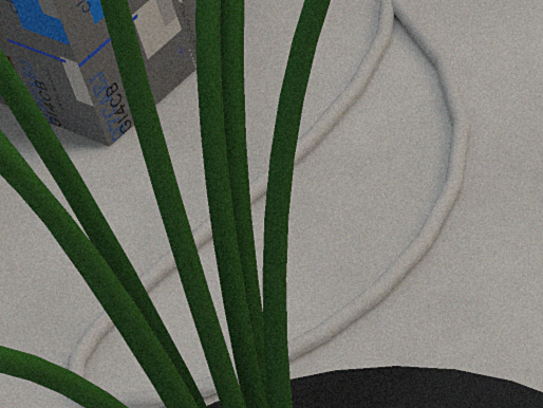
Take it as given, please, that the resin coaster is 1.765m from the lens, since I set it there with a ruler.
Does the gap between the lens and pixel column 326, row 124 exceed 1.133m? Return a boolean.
false
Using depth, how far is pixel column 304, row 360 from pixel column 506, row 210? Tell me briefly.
About 0.077m, straight-line.
